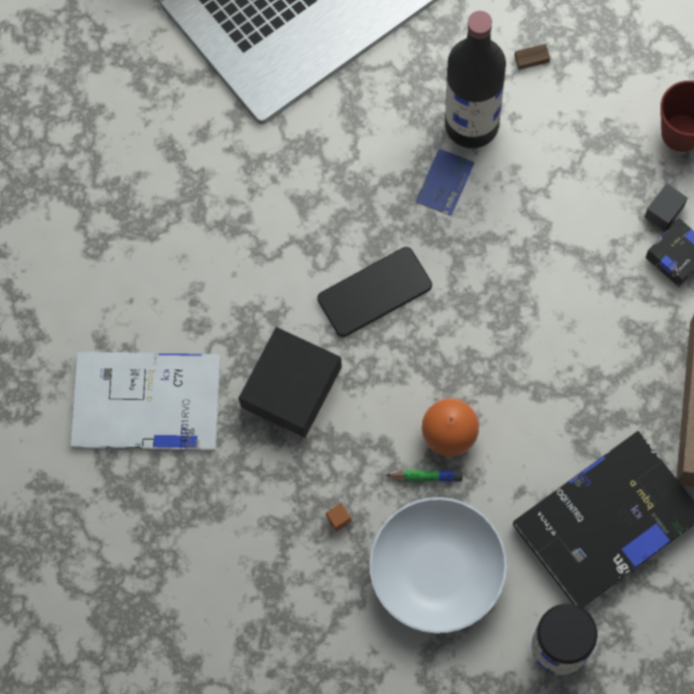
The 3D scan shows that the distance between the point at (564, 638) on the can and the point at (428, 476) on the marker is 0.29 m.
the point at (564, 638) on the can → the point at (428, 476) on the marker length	0.29 m.
